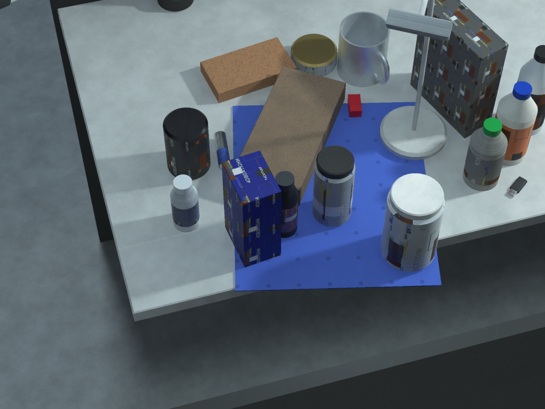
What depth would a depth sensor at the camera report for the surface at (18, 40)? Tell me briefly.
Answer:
Close to 323 cm.
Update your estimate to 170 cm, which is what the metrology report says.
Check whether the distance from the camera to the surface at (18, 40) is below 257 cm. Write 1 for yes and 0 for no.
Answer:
1
